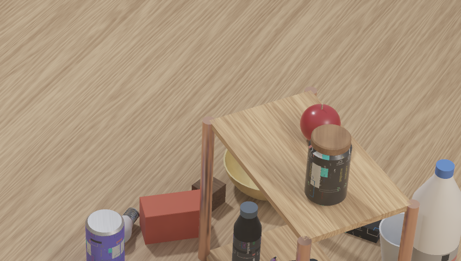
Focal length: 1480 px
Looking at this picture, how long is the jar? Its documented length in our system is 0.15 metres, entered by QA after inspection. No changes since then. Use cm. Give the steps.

Real size = 15.0 cm (as stated)
So the length is 15.0 cm.
